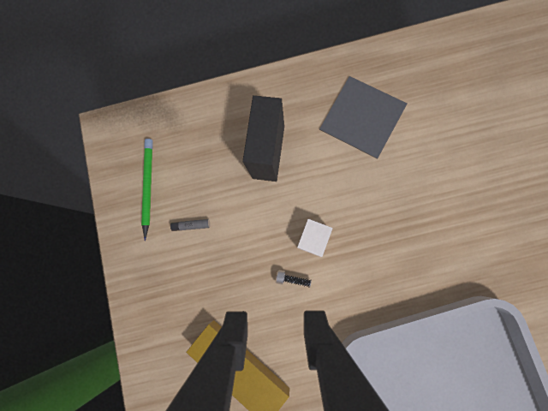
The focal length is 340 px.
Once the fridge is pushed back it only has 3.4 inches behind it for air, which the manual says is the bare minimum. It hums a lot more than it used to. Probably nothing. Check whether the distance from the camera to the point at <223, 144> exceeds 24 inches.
no
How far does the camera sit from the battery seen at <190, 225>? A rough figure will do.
I'd say 15 inches.
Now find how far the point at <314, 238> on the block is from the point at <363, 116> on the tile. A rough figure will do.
They're about 6 inches apart.
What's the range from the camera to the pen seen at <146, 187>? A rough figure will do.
The camera is 16 inches from the pen seen at <146, 187>.
